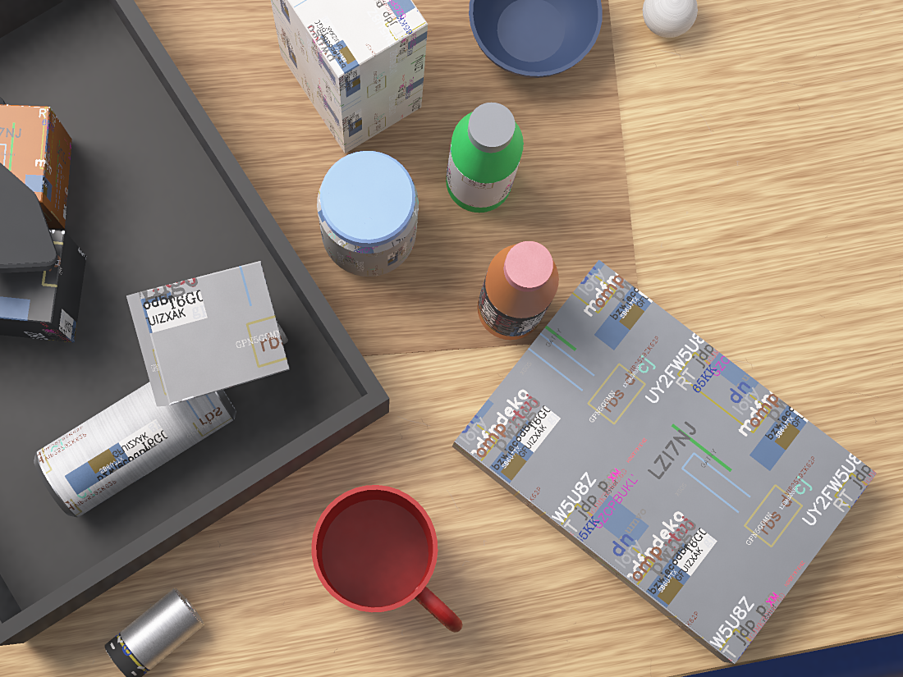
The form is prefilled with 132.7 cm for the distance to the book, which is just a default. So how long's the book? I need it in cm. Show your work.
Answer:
Depth ≈ 101.8 cm
Opposite edges: (523, 354), (804, 570)
Size in pixels = sqrt((804 - 523)^2 + (570 - 354)^2) = 354 px
Focal length ≈ 1480 px
Actual size = depth * size in pixels / focal length = 101.8 * 354 / 1480 = 24.3 cm
